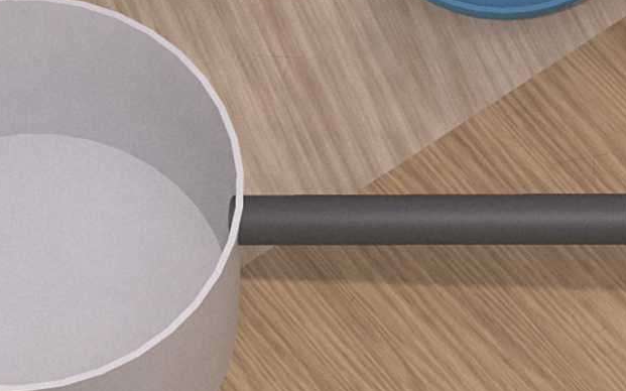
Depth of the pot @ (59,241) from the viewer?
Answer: 1.56m.
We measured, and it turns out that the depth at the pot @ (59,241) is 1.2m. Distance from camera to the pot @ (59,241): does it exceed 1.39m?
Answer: No.
